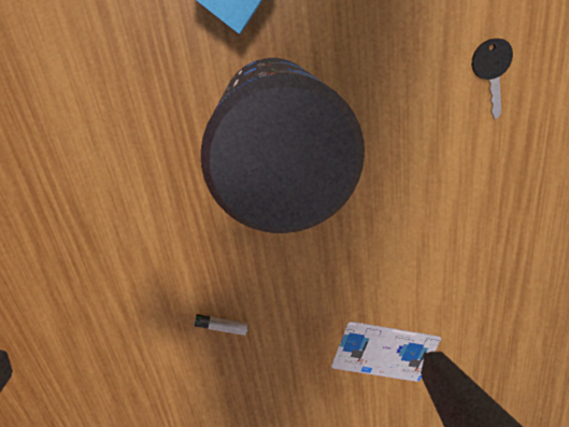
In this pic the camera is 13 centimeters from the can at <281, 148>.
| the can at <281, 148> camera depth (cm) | 13 |
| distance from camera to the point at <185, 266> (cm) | 26 |
